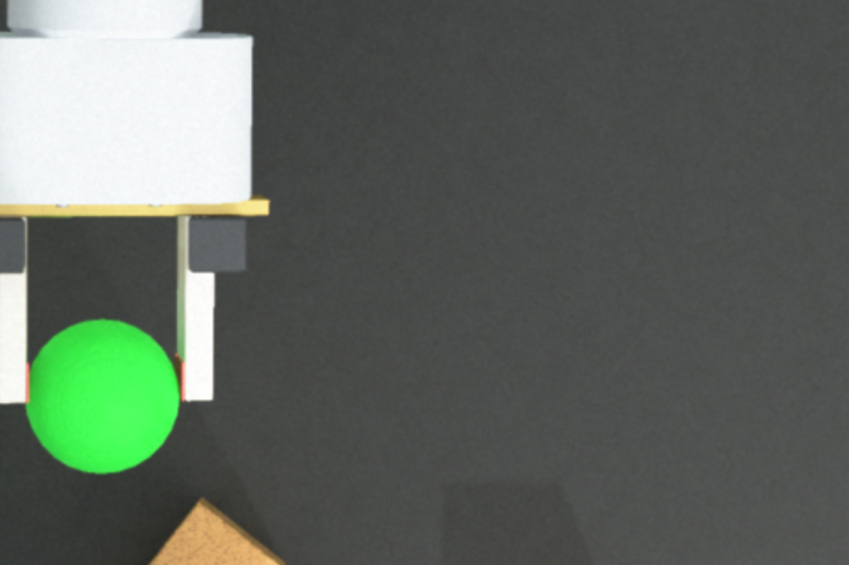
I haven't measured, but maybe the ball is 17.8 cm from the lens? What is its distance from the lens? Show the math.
Physical size ≈ 5.6 cm
Endpoints: (48, 449), (155, 342)
Apparent size = √((155 - 48)² + (449 - 342)²) = 151 px
Focal length ≈ 3280 px
Depth = focal length × physical size / apparent size = 3280 × 5.6 / 151 = 121.6 cm
